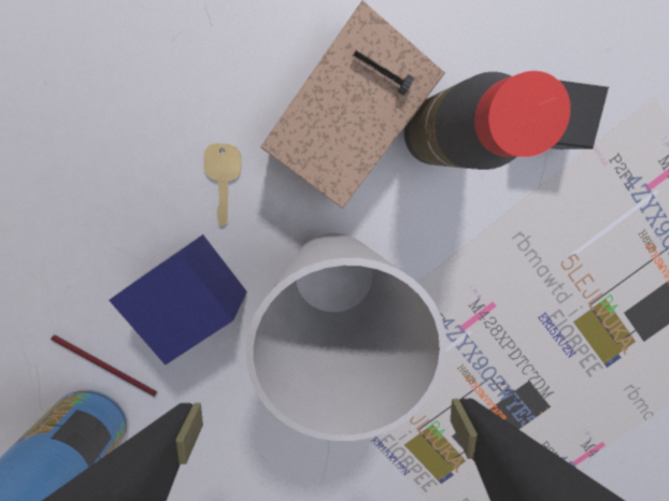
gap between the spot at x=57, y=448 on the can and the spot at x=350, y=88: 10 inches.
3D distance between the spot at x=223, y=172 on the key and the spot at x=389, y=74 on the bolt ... 4.6 inches.
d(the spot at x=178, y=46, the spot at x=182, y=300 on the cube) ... 5.8 inches.
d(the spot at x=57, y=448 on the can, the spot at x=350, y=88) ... 10 inches.
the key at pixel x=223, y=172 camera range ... 9.6 inches.
